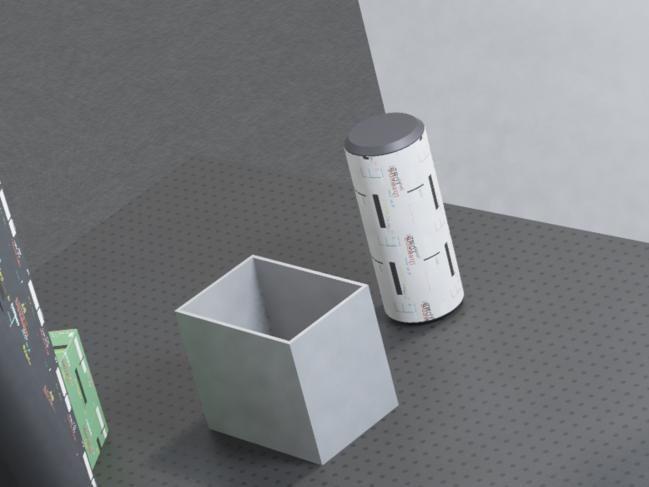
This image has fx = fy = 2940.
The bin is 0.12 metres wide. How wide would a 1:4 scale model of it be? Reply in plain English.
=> That comes to 0.03 metres.
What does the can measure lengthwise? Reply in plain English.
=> The span of the can along its longest direction is 0.14 metres.
